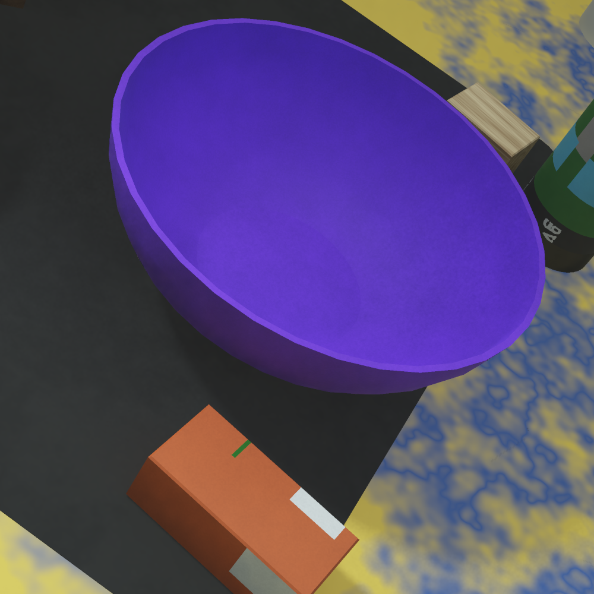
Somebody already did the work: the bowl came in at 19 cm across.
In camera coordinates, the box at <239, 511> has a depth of 45.1 cm.
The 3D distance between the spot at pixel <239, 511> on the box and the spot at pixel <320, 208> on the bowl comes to 20 cm.
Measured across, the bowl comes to 19 cm.
